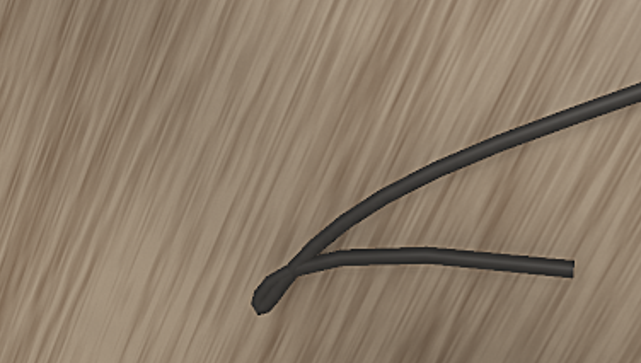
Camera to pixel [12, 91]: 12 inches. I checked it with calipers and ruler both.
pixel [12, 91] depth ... 12 inches
